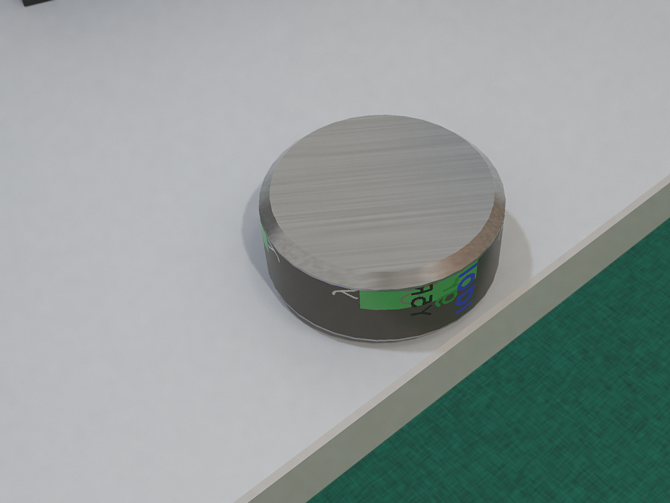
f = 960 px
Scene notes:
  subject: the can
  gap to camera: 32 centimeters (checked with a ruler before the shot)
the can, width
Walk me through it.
Depth ≈ 32.0 cm, as given
Edge pixels: (261, 228), (502, 228)
Size in the image = 502 - 261 = 241 px
Physical size = depth × size in the image / focal length = 32.0 × 241 / 960 = 8.0 cm
